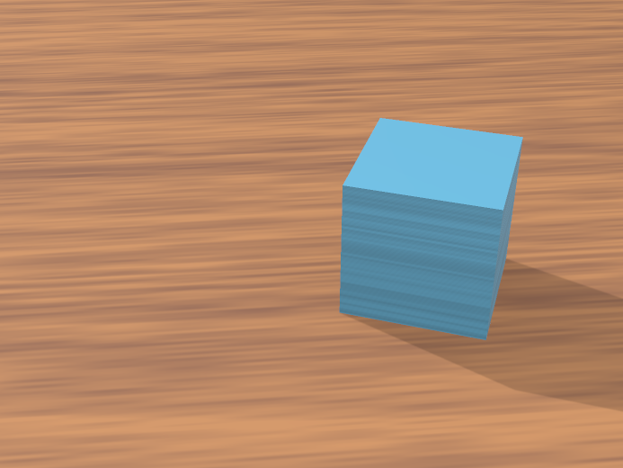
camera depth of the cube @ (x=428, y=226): 9 inches
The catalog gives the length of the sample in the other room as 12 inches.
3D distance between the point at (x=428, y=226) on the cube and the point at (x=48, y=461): 4 inches
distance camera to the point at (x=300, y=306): 10 inches
